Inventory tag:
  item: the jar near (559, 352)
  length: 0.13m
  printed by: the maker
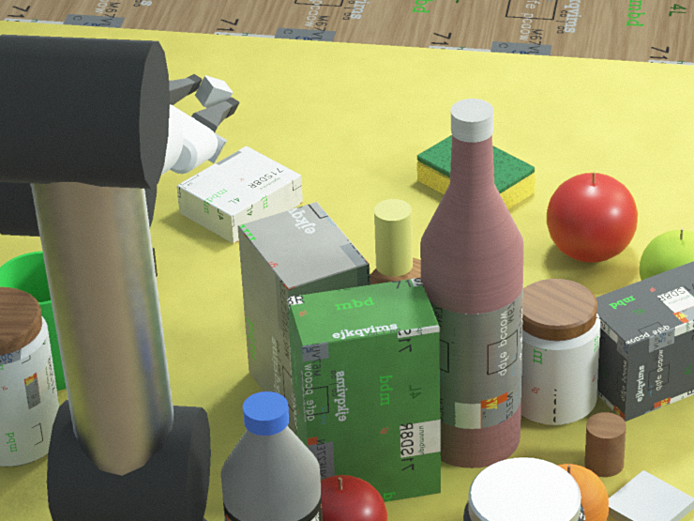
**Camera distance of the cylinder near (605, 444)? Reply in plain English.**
1.96m from the camera.

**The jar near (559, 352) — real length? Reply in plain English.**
0.13m end to end.

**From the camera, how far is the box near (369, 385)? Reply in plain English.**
That's 1.87m.

